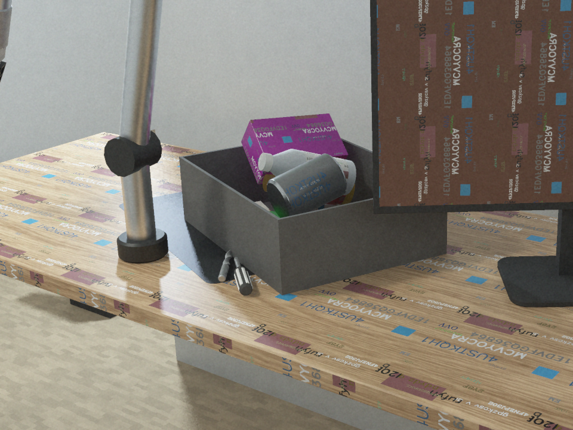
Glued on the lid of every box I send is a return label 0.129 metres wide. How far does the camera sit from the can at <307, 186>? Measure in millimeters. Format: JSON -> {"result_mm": 1506}
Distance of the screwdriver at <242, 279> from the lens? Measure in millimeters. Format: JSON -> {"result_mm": 1457}
